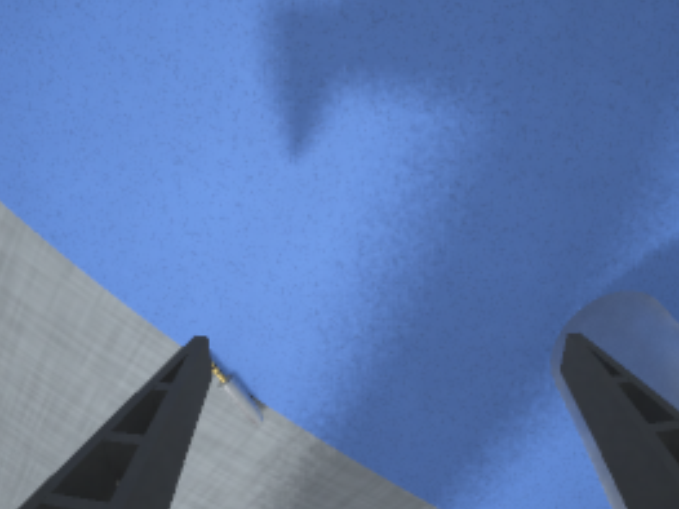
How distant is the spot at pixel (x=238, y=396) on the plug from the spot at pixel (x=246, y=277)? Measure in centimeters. 6.1
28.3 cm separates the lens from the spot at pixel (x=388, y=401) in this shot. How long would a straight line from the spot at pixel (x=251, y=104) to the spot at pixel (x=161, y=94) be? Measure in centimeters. 4.1
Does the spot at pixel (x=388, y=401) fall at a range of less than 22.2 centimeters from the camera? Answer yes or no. no
